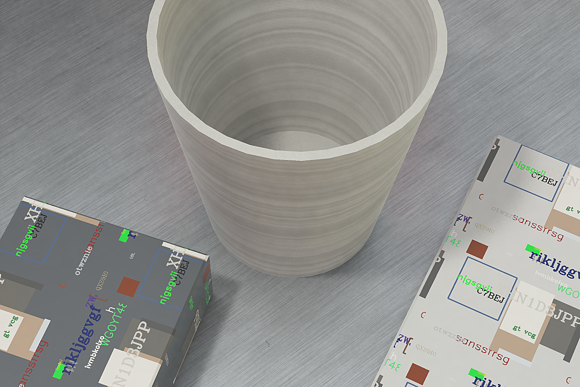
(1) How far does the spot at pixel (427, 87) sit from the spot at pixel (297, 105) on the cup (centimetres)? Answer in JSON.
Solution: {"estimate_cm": 10.2}
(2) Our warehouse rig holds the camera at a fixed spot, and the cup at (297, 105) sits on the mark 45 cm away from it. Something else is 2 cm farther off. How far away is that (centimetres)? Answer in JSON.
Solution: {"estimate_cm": 47}
